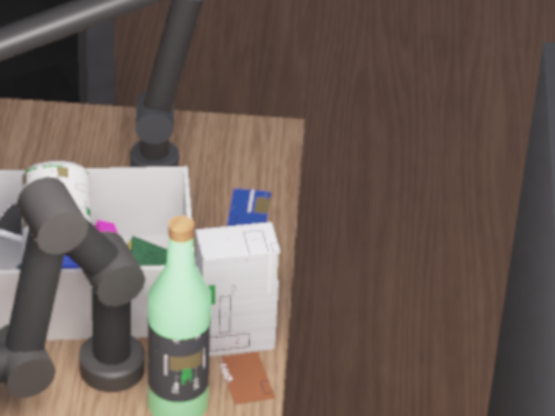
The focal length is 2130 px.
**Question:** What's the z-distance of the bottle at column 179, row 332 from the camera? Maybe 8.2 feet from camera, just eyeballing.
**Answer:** Roughly 8.4 feet.

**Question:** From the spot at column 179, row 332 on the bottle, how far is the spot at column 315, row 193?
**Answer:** Around 4.9 feet.

